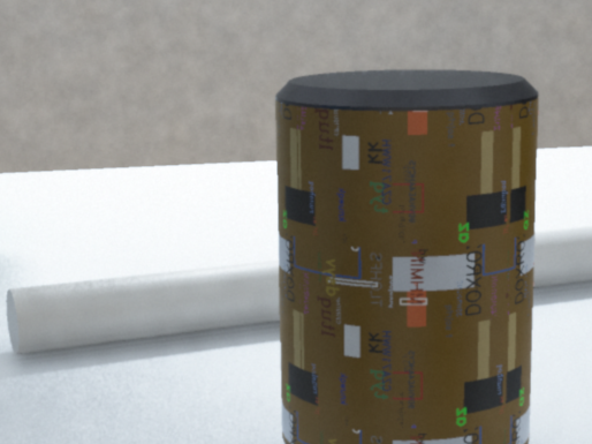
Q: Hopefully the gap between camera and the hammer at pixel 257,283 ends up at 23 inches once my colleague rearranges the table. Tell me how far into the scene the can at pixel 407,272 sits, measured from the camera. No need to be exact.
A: 13 inches
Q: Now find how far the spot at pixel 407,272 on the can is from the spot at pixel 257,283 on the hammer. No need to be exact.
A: 7 inches
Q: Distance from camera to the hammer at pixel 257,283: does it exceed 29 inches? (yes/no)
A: no
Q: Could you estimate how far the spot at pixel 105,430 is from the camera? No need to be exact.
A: 16 inches
